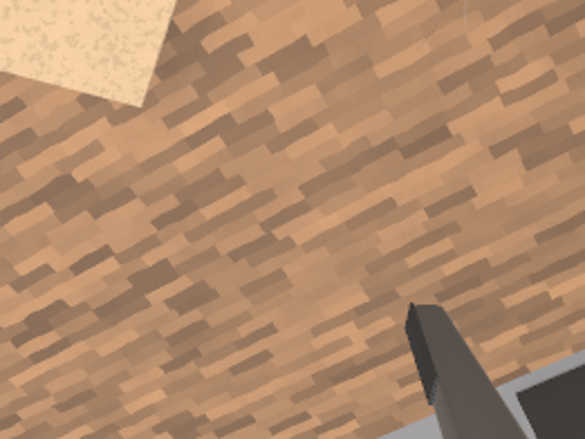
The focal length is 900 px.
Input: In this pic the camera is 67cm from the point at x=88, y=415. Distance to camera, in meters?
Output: It's 0.67 m away.
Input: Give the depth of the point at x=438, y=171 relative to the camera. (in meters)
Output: 0.589 m.
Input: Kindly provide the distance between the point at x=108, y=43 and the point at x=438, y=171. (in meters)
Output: I get 0.239 m.
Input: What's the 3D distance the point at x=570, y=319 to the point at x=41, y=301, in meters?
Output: It comes to 0.371 m.
